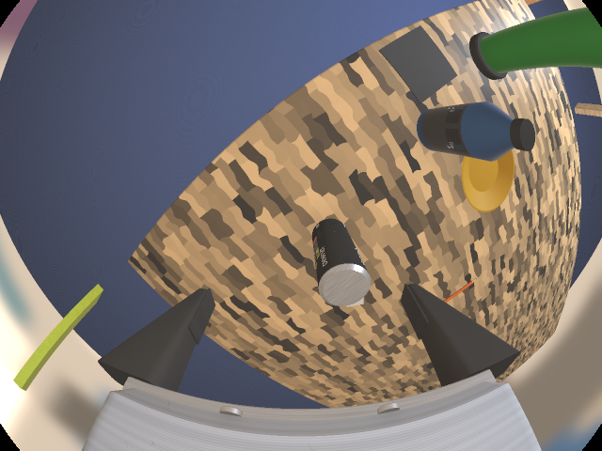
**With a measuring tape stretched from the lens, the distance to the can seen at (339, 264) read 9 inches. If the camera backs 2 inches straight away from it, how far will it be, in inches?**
11 inches.

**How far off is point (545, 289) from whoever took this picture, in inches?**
19 inches.

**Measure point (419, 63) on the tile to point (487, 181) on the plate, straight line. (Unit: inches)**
10 inches.

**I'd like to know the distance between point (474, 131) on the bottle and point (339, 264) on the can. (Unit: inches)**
8 inches.

